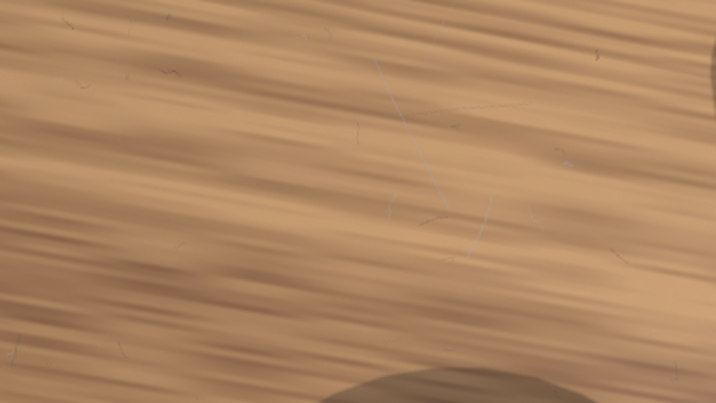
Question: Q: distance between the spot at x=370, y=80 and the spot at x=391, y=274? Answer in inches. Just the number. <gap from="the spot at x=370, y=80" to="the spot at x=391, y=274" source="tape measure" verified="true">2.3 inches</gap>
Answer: 2.3

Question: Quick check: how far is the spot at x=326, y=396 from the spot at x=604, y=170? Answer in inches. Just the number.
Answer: 4.3

